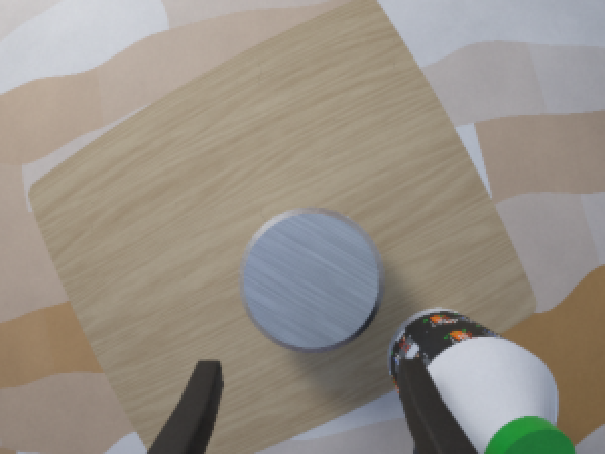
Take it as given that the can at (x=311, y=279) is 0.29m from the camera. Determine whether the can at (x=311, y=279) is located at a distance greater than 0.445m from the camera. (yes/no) no
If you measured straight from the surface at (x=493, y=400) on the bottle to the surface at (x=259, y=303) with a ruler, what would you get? 0.165m
